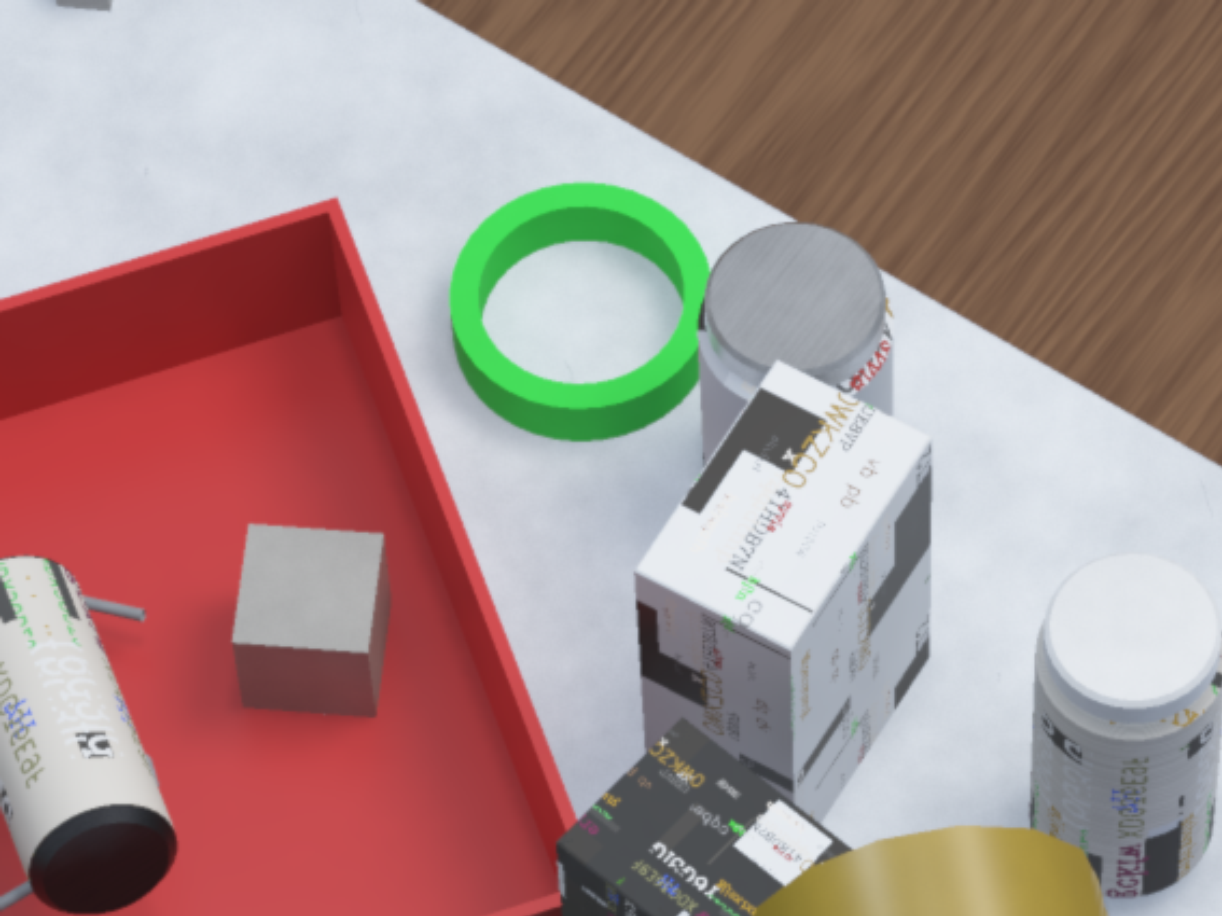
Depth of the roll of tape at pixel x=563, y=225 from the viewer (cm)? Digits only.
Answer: 278
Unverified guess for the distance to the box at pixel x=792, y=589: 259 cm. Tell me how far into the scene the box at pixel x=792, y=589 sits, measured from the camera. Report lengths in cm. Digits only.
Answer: 254
